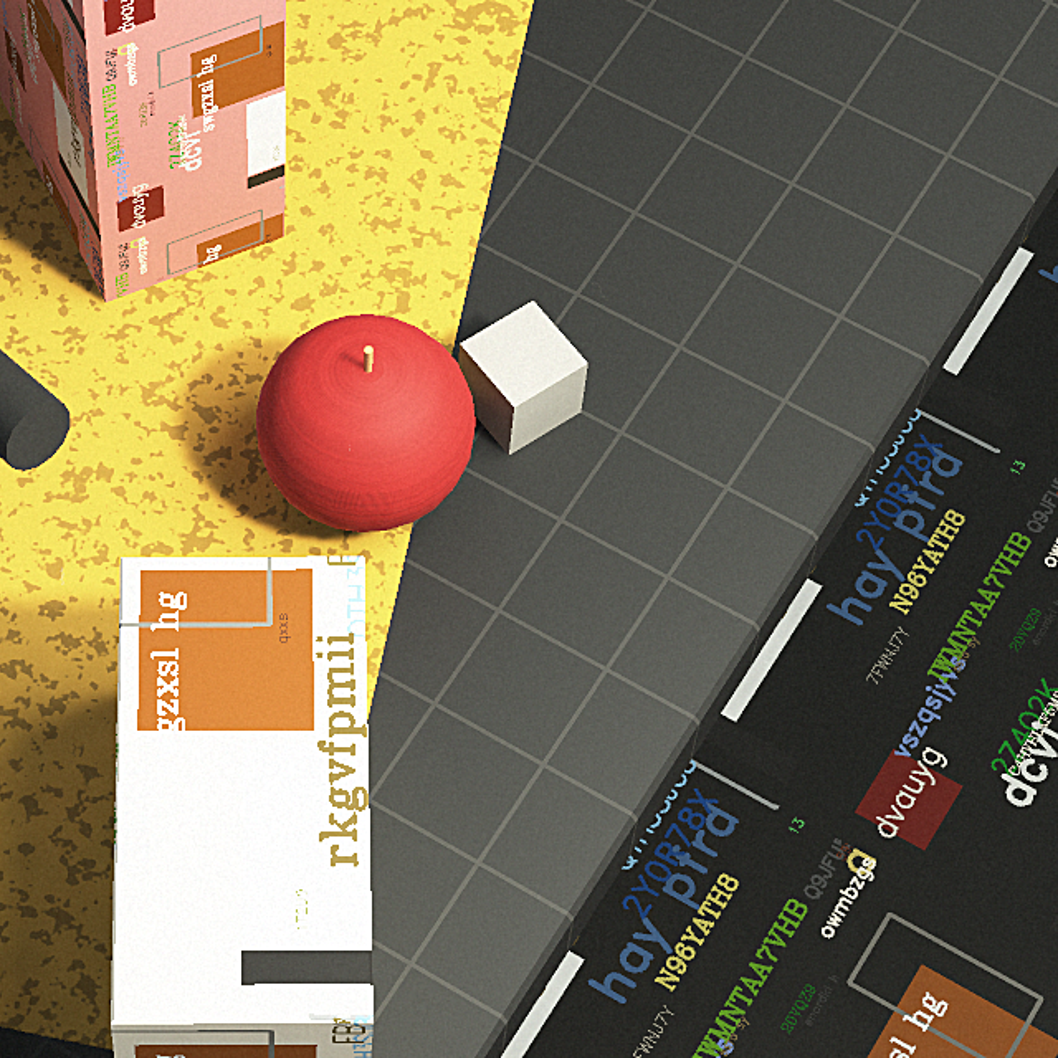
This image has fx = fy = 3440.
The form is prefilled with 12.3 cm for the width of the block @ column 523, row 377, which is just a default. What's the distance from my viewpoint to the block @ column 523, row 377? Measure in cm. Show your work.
Real size ≈ 3.5 cm
Endpoints: (473, 405), (573, 346)
Size in the image = sqrt((573 - 473)^2 + (405 - 346)^2) = 116 px
Depth = focal length * real size / size in the image = 3440 * 3.5 / 116 = 103.8 cm
